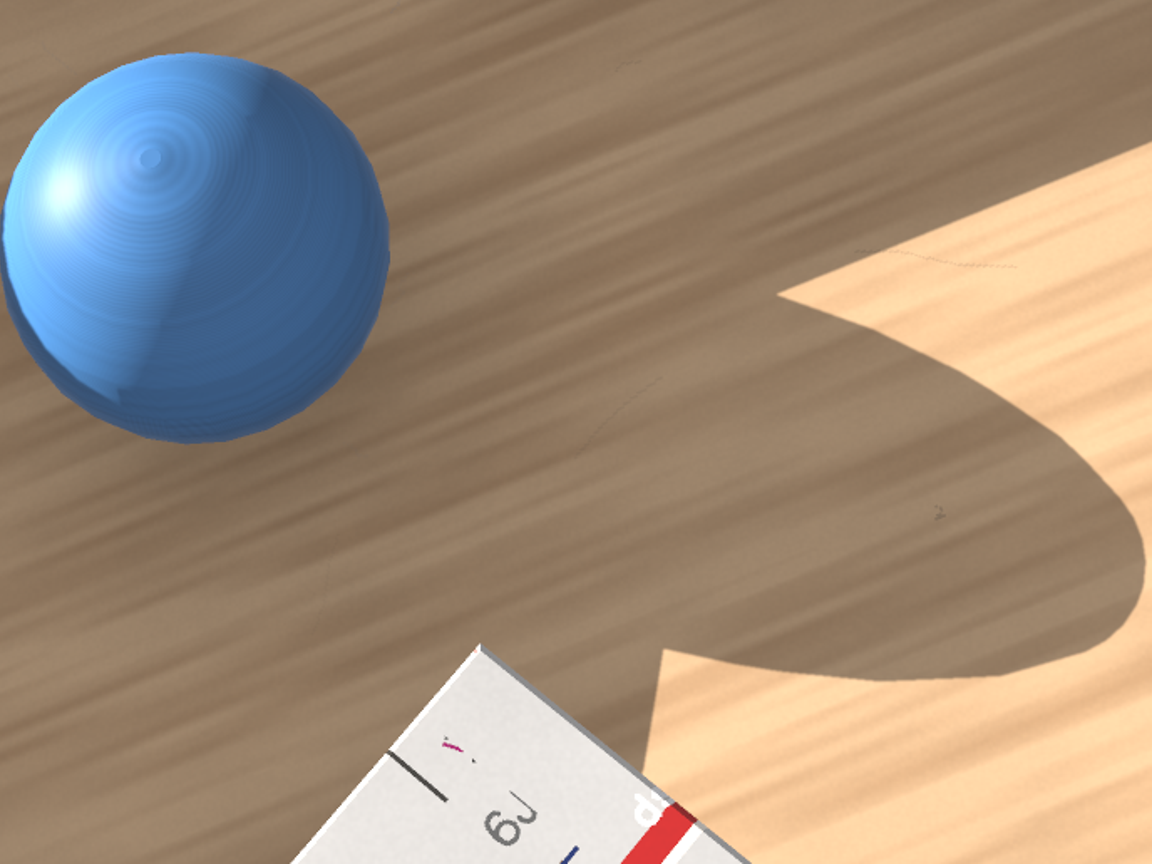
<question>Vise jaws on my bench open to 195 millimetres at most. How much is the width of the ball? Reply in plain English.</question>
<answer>Approximately 55 millimetres.</answer>
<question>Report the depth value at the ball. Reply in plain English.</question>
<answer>The camera is 356 millimetres from the ball.</answer>
